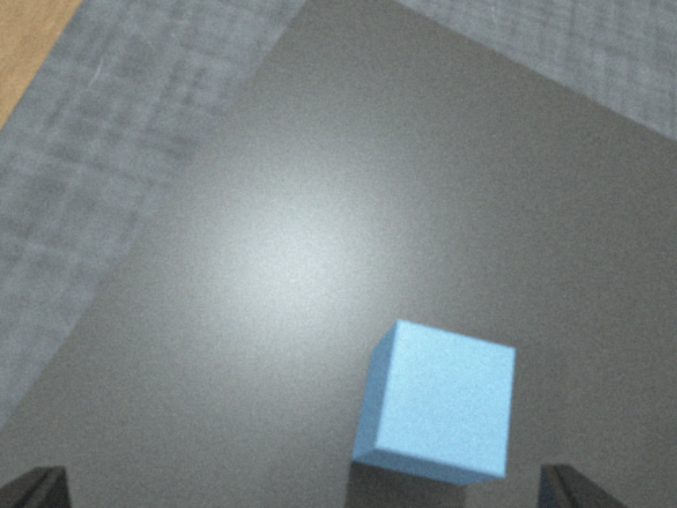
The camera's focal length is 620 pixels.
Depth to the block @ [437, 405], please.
152 mm

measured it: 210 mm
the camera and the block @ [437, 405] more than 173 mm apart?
yep

